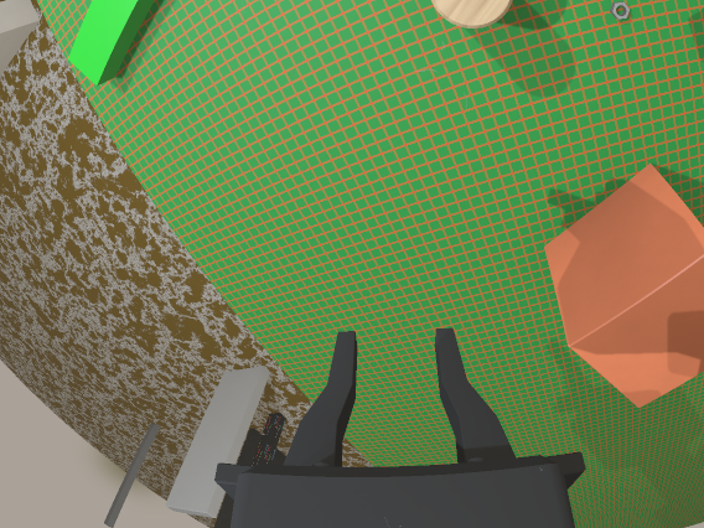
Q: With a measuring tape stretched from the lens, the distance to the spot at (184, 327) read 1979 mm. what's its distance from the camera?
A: 1979 mm, going by the figure you gave.
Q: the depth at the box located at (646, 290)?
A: The depth is 181 mm.
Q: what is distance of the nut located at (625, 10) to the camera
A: The depth is 175 mm.
